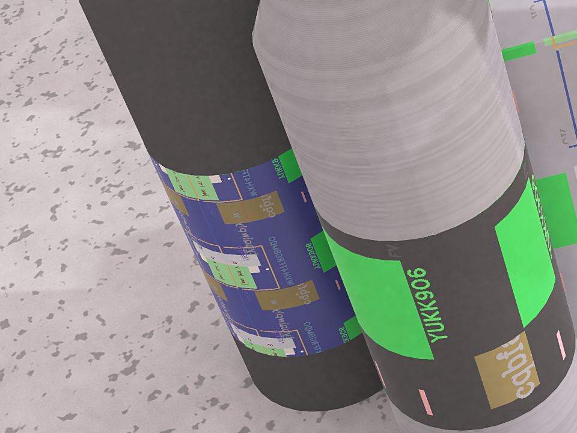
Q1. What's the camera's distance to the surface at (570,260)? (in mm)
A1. 741

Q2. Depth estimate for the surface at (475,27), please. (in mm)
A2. 606

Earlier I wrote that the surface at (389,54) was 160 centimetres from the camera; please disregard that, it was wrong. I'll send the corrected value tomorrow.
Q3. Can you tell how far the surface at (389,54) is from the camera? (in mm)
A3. 591

